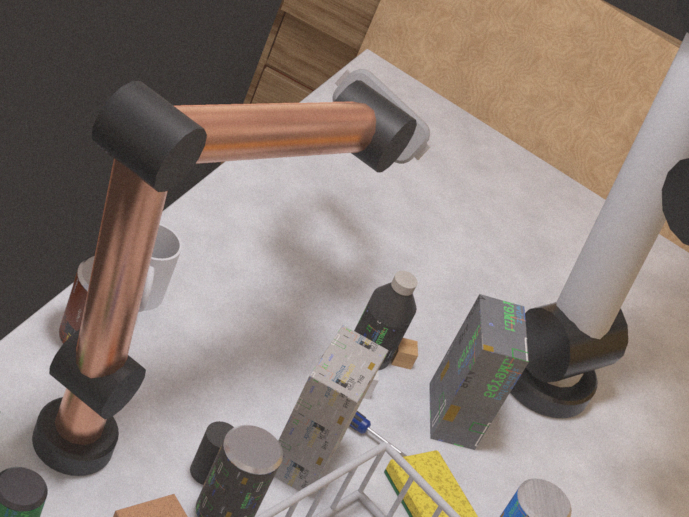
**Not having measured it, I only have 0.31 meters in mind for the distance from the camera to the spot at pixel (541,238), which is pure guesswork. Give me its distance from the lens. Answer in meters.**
2.3 meters.

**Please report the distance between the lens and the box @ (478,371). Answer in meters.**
1.85 meters.

